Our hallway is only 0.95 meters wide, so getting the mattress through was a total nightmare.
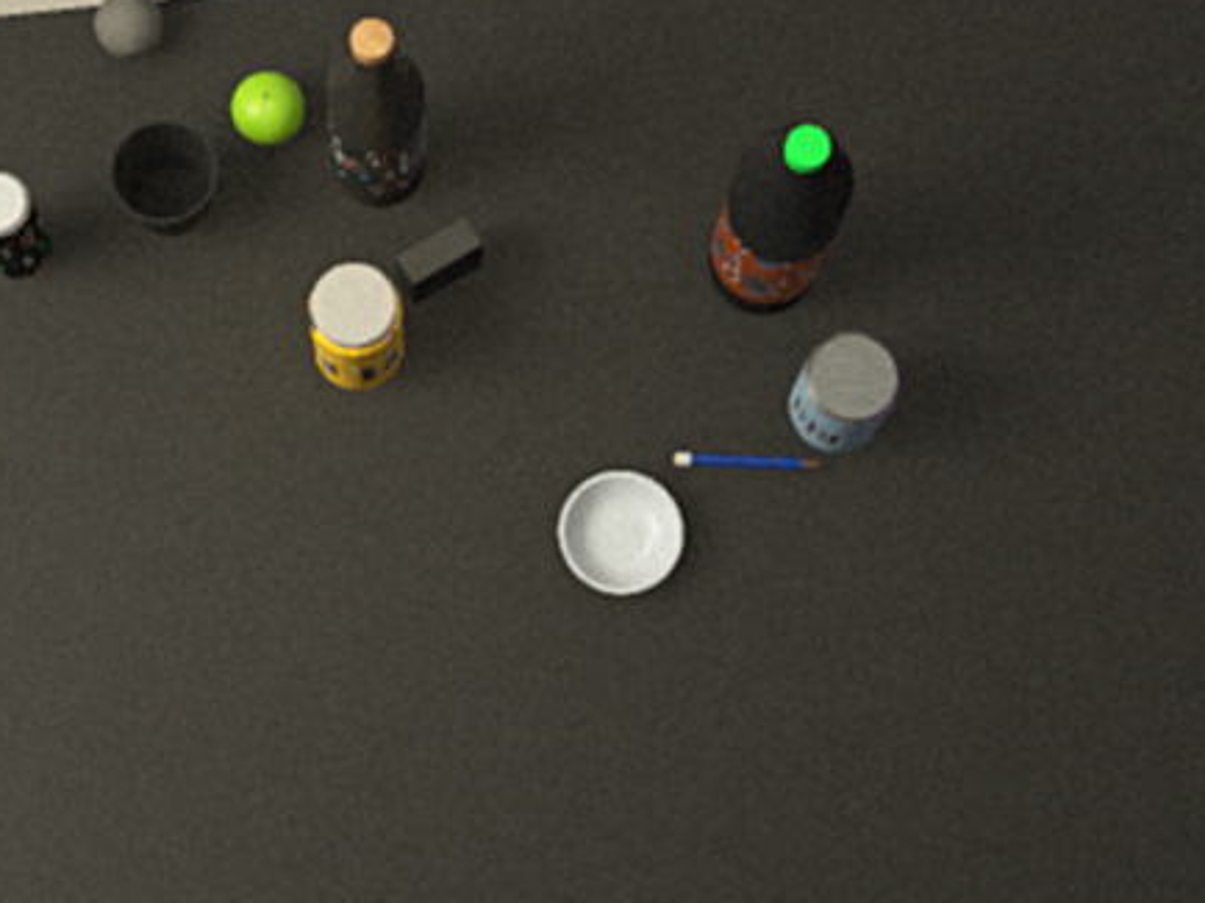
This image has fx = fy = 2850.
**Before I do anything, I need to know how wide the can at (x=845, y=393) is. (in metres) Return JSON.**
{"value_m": 0.07}

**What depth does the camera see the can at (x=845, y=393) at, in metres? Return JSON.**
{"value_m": 2.2}

